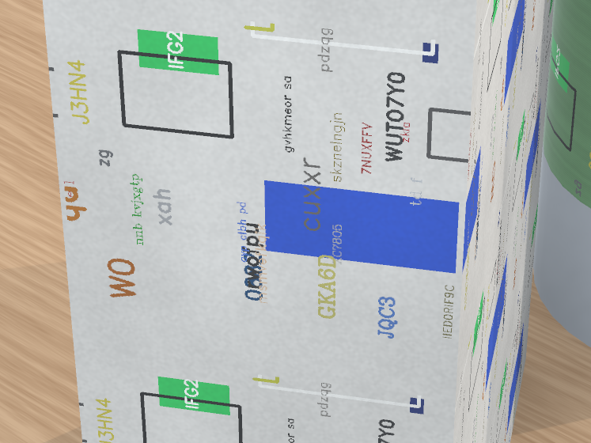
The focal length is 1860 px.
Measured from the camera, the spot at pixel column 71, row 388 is 18 inches away.
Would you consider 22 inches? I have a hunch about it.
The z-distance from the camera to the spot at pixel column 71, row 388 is 18 inches.
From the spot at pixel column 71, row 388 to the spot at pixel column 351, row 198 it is 8 inches.
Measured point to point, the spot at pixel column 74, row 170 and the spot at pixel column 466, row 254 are 2 inches apart.
